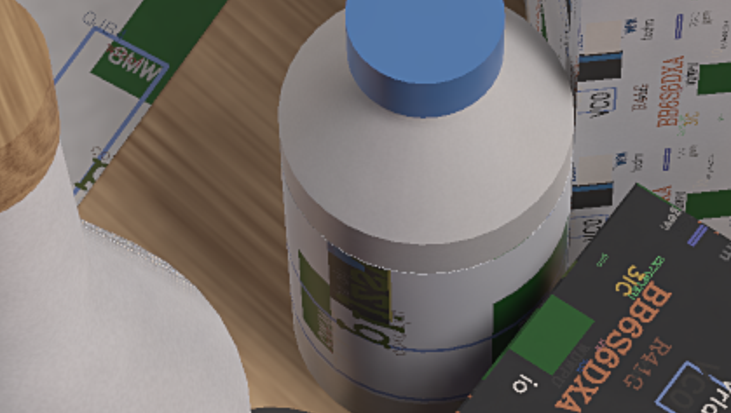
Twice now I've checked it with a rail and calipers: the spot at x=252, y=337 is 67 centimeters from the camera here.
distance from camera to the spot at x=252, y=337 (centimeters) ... 67
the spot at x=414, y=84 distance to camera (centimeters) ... 58.7
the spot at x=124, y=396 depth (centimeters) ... 48.5
